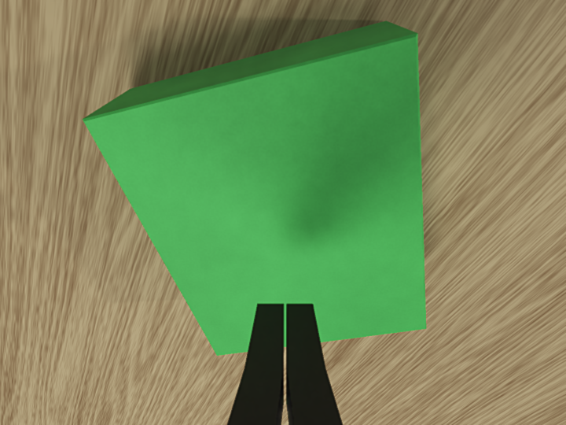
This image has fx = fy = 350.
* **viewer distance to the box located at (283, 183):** 14 cm
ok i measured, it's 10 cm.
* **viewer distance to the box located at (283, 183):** 10 cm
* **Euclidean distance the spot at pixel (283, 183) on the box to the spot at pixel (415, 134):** 4 cm
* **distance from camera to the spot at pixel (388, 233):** 11 cm
